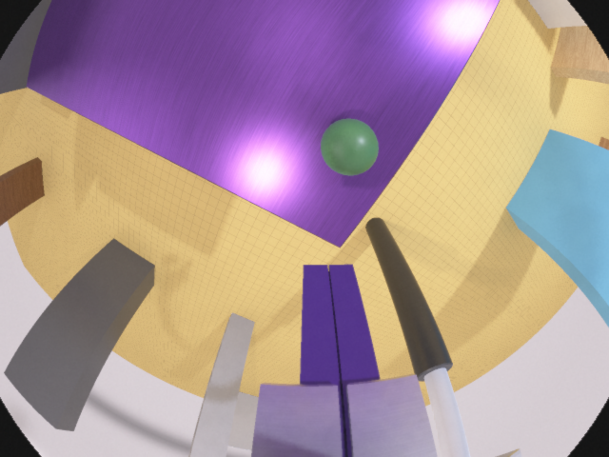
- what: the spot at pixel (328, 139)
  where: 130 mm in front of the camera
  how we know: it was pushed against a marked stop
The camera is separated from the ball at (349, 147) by 124 mm.
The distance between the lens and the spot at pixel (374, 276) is 1087 mm.
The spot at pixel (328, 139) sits 130 mm from the camera.
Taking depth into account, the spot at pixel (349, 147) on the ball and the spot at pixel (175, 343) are 2311 mm apart.
